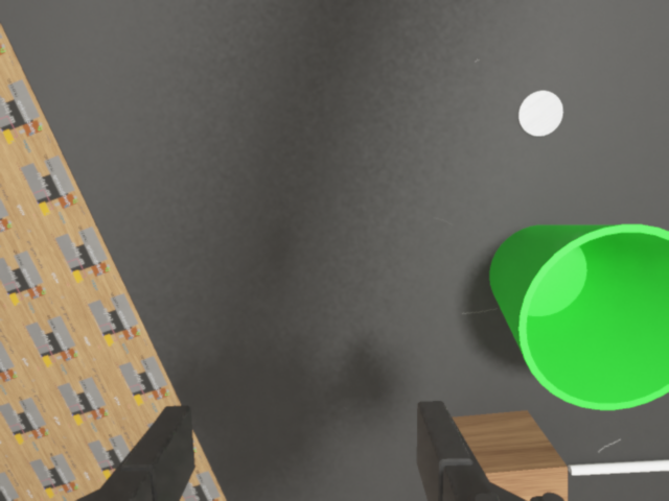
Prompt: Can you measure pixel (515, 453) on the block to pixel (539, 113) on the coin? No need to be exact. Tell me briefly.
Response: Close to 8 inches.

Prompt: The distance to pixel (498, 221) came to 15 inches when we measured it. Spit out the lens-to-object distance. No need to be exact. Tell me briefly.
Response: The camera is 15 inches from pixel (498, 221).

